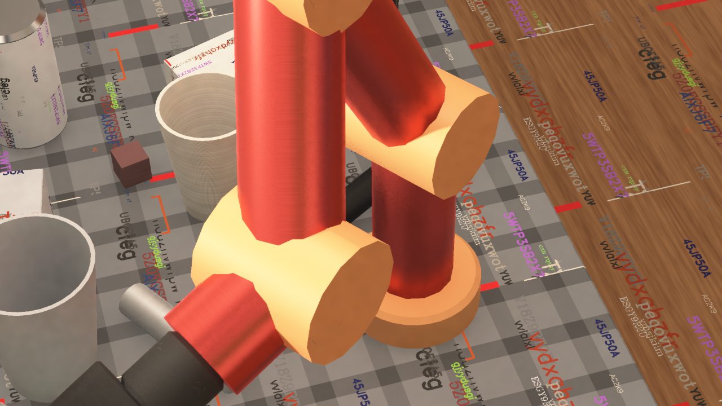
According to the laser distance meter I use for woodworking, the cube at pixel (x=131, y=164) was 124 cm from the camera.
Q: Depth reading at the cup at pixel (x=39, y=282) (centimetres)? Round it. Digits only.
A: 112
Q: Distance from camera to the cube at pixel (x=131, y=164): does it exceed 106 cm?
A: Yes.
